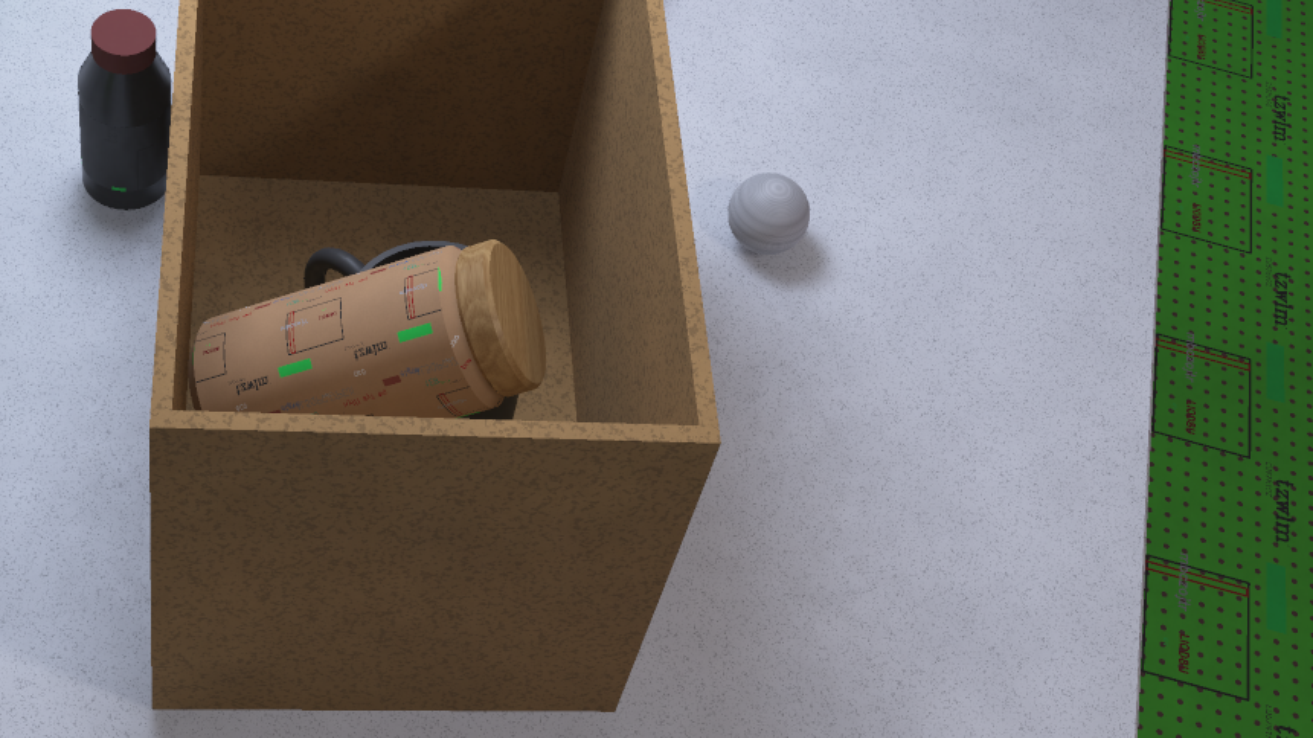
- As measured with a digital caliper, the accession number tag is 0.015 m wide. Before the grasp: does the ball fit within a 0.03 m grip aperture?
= No.
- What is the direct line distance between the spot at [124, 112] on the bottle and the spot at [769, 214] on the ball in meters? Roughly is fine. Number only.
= 0.32
